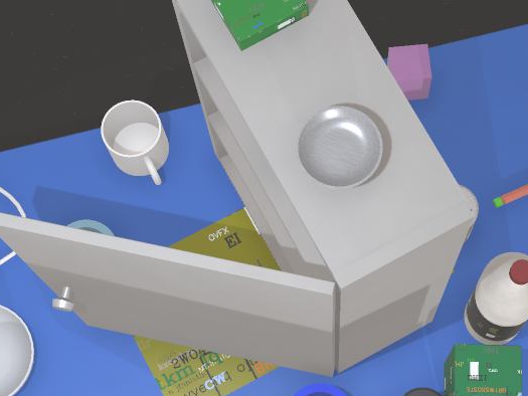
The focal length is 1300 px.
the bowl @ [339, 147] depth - 1.39 m
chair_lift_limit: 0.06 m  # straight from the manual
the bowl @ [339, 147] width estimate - 0.09 m
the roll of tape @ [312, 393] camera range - 1.89 m
